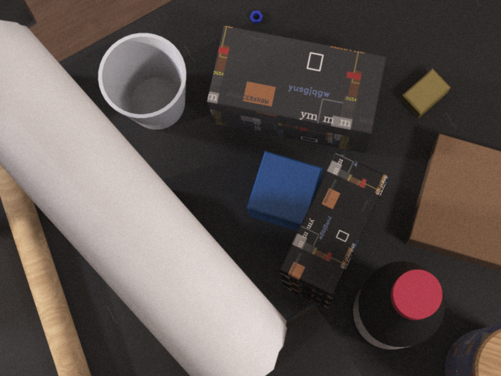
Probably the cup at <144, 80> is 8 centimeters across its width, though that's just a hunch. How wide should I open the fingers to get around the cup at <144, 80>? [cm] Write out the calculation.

Depth ≈ 79.5 cm
Opposite edges: (105, 53), (185, 100)
Apparent span = √((185 − 105)² + (100 − 53)²) = 93 px
Focal length ≈ 1000 px
True span = depth × apparent span / focal length = 79.5 × 93 / 1000 = 7.4 cm
